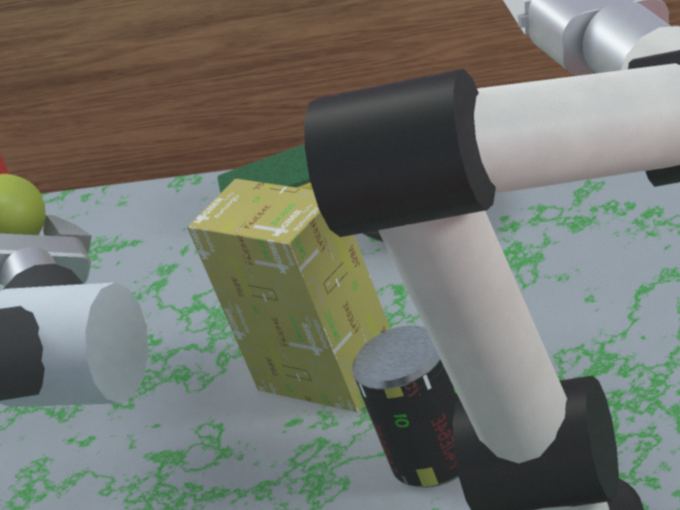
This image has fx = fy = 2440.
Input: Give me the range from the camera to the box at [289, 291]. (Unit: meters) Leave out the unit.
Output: 1.95
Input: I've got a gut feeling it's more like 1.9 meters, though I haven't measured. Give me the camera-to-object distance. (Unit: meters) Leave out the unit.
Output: 1.95
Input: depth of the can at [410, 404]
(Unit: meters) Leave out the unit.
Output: 1.85
